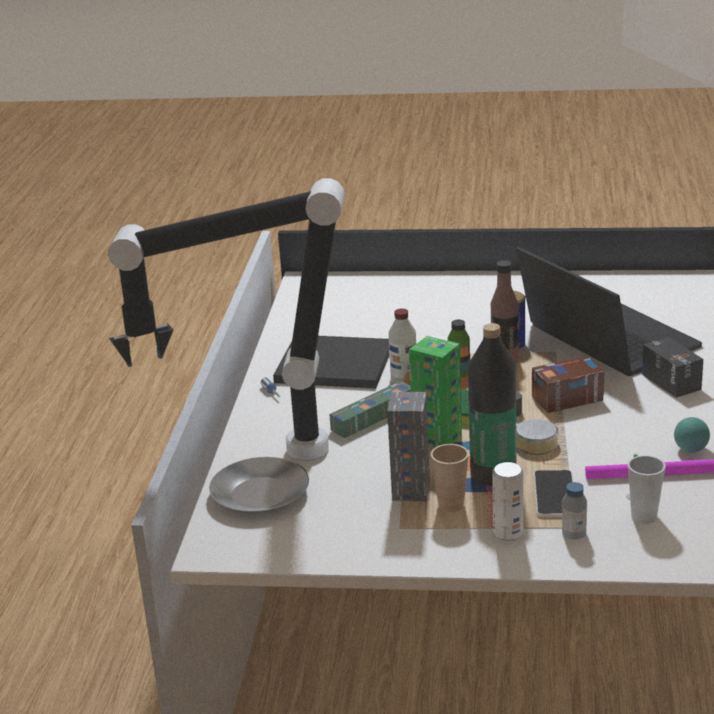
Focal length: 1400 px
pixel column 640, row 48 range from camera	7.52 metres
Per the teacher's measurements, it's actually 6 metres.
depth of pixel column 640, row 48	6 metres
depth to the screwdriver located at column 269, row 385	2.38 metres
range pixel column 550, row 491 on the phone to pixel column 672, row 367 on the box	0.37 metres
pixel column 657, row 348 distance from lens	2.33 metres
